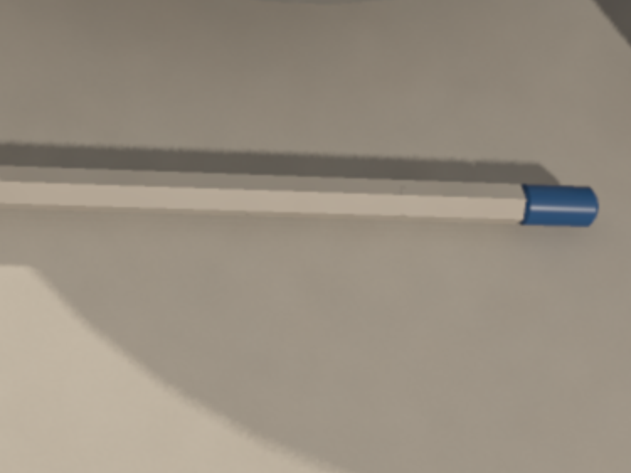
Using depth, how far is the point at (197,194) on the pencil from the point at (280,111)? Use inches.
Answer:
They're about 1.4 inches apart.
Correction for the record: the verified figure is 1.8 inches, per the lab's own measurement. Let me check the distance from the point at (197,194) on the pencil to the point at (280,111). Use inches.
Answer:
It comes to 1.8 inches.
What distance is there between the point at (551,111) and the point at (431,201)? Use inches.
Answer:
I get 2.3 inches.
